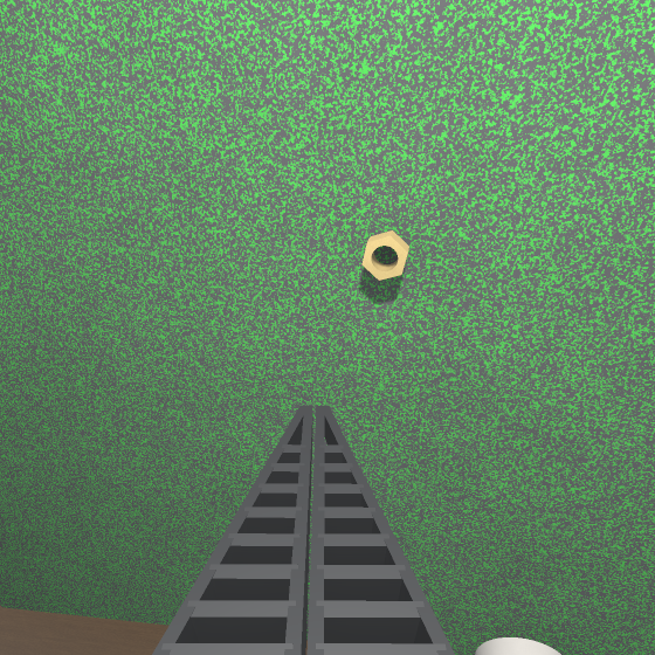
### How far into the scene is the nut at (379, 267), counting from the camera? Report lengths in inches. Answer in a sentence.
Measured from the camera, the nut at (379, 267) is 10.7 inches away.

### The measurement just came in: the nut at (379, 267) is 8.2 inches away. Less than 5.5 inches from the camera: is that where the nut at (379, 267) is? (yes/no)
no

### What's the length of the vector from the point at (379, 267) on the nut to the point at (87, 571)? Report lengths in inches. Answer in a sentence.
A string stretched from the point at (379, 267) on the nut to the point at (87, 571) would measure 17.5 inches.

